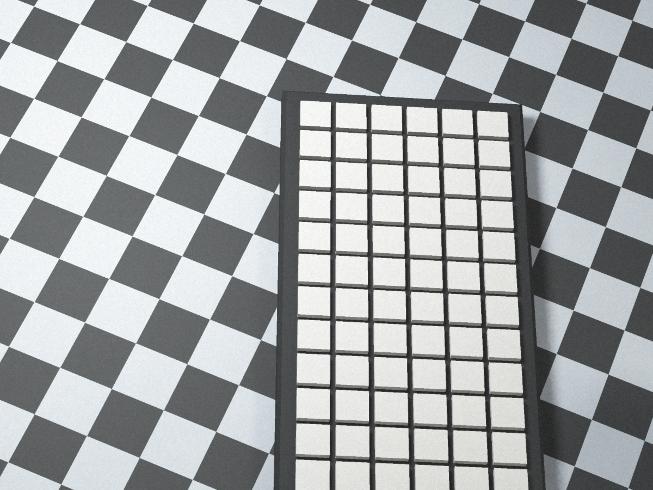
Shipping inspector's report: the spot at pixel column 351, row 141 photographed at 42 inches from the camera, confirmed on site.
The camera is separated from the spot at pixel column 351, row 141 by 42 inches.
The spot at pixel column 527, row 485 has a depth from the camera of 38 inches.
